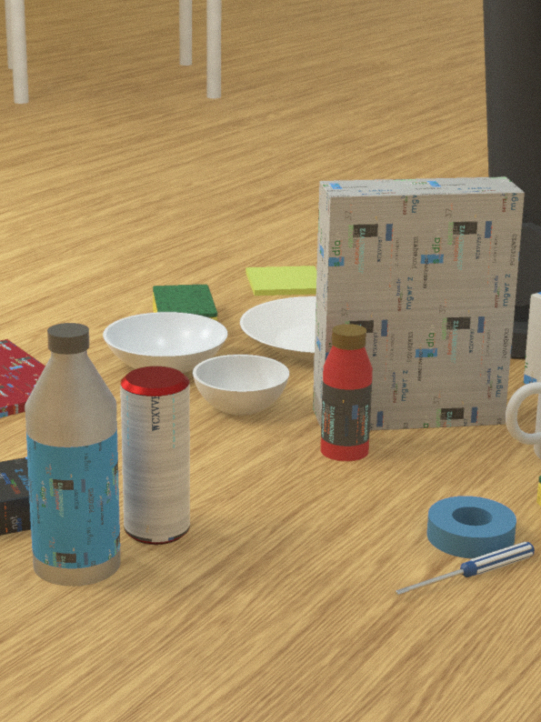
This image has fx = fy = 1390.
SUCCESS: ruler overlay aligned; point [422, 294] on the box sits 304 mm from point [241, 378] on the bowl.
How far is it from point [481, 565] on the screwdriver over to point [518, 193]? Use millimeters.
497

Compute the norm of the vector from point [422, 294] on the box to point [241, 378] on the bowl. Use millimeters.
304

